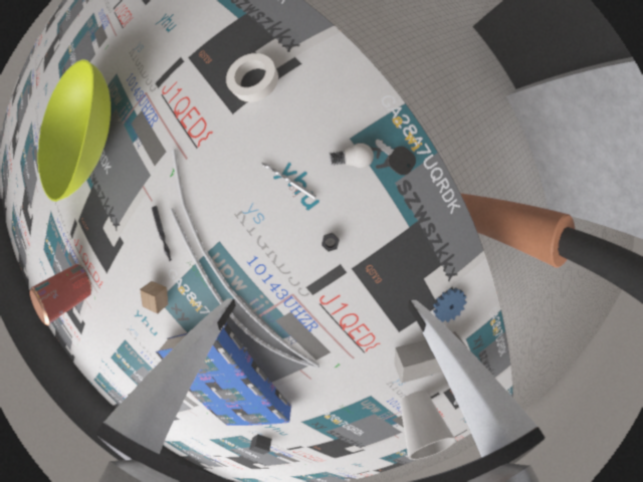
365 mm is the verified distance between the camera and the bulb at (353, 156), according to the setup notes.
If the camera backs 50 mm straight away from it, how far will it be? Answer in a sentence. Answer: That comes to 415 mm.
